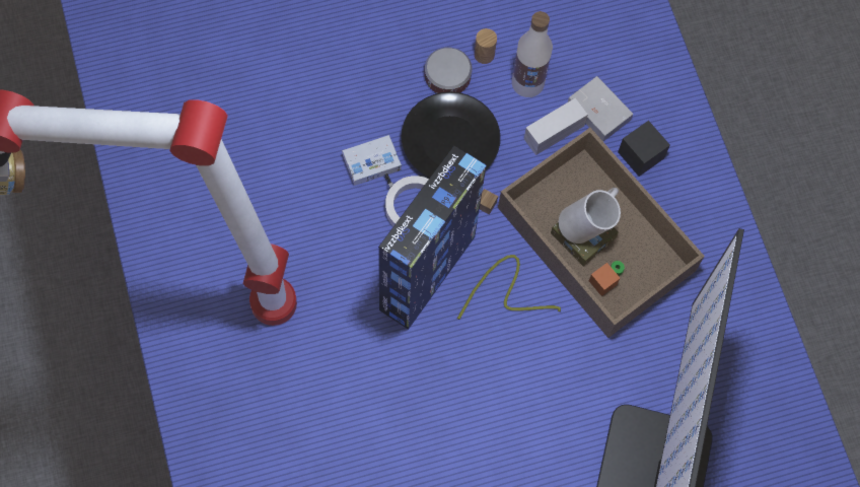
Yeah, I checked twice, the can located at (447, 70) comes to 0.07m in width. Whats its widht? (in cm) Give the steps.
True span ≈ 7.0 cm, as given
There's nothing to calculate: the width is 7.0 cm.
